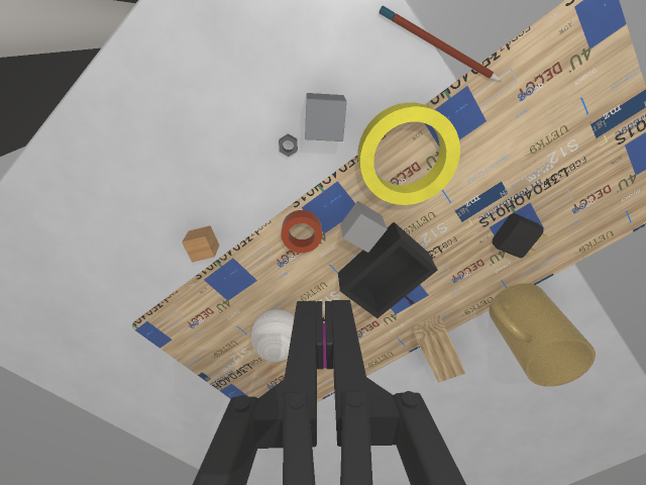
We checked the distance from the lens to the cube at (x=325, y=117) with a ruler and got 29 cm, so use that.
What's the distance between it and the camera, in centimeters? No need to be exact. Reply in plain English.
The cube at (x=325, y=117) is at a depth of 29 cm.
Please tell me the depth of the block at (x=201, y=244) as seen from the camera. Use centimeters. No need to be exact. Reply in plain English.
Relative to the camera, the block at (x=201, y=244) sits at a depth of 35 cm.
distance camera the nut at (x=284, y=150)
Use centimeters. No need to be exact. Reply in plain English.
The camera sees the nut at (x=284, y=150) at a depth of 33 cm.
